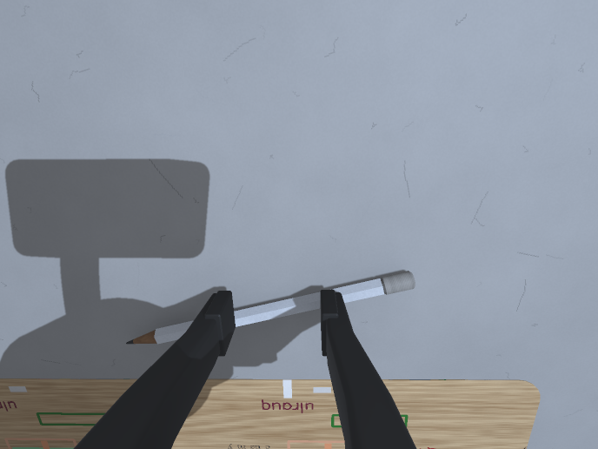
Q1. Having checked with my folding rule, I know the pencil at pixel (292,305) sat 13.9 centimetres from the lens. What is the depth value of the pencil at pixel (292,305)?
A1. 13.9 centimetres

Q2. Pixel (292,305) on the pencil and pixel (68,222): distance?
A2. 10.2 centimetres

